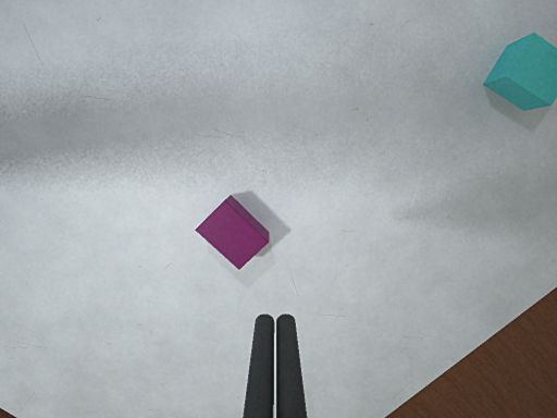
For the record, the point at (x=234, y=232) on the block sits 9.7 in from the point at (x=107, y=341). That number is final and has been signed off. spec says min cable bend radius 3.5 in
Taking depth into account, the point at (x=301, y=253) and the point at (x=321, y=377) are 7.7 in apart.
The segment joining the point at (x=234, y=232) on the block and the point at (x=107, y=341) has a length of 9.7 in.
